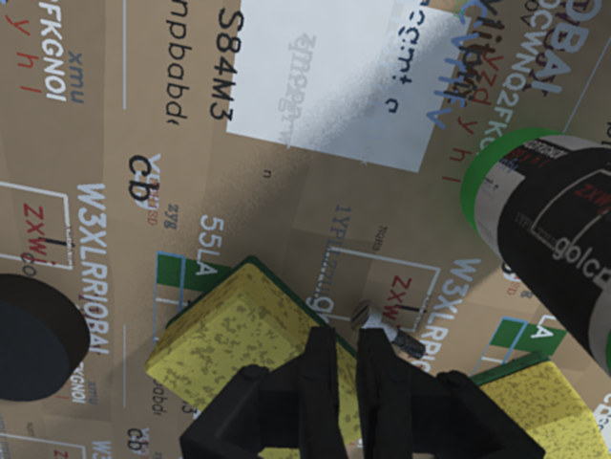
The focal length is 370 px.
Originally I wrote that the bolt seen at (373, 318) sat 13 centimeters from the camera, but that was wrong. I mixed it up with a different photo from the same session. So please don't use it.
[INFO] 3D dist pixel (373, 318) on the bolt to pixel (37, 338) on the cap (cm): 14.5
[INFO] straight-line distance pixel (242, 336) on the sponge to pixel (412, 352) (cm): 7.9
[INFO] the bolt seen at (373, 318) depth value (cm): 15.7
